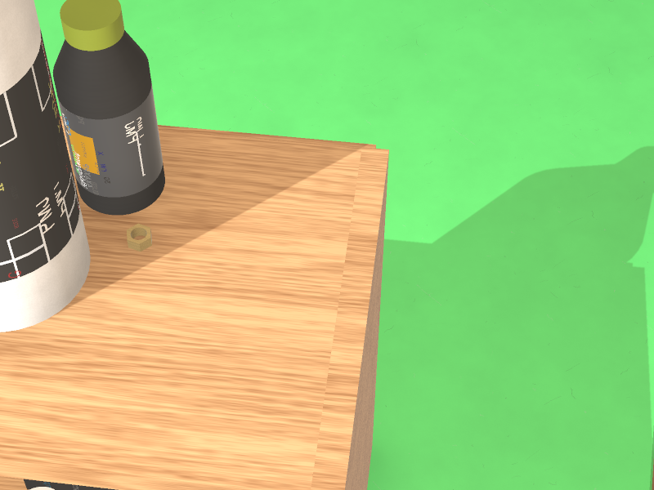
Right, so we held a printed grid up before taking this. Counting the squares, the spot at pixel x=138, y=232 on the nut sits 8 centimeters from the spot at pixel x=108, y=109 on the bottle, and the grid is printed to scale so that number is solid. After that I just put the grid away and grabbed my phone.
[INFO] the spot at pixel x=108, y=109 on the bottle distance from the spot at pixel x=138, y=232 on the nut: 8 centimeters.
